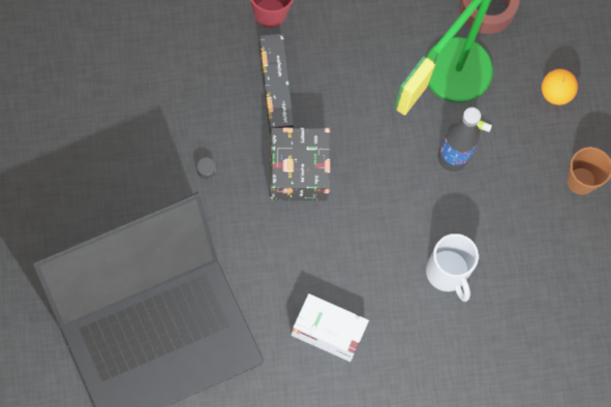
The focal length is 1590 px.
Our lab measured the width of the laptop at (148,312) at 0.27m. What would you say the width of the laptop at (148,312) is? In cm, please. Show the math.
Physical span ~ 27.0 cm (given)
No estimate is needed, so the answer is 27.0 cm.
